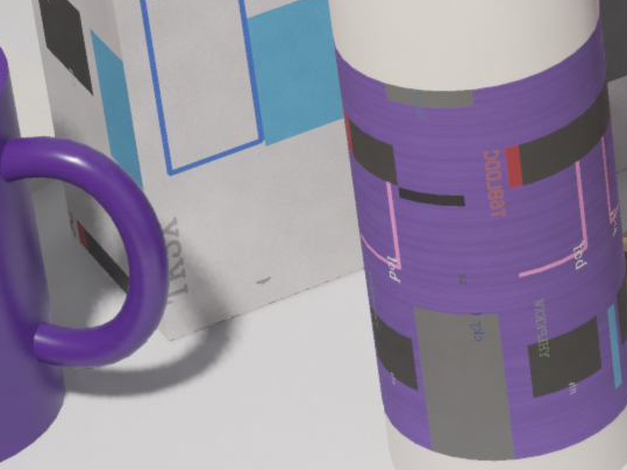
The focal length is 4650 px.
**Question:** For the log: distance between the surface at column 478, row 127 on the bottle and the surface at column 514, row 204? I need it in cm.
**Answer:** 2.3 cm

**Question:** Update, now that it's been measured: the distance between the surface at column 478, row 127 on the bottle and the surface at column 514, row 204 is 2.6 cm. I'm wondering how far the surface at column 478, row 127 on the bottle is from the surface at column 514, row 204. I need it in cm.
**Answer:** 2.6 cm

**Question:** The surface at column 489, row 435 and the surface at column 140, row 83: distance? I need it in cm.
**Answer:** 14.6 cm

